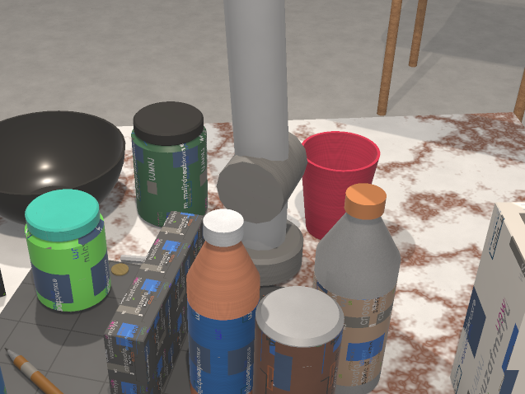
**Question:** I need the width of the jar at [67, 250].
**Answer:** 2.9 in.

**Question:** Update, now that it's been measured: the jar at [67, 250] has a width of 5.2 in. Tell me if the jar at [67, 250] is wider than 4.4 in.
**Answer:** Yes.

